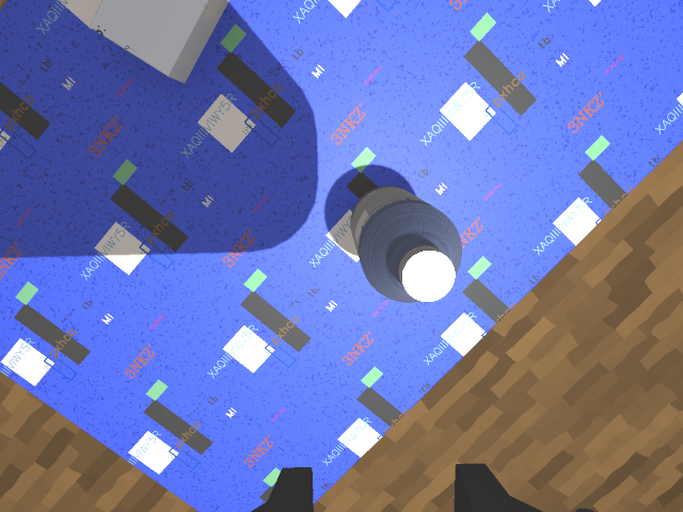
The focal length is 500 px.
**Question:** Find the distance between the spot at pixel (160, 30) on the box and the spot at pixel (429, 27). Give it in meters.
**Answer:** ~0.219m

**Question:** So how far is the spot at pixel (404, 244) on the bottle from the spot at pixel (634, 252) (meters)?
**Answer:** ~1.055m

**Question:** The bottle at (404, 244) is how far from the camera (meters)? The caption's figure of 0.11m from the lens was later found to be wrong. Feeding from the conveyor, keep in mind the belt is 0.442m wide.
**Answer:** ~0.3m

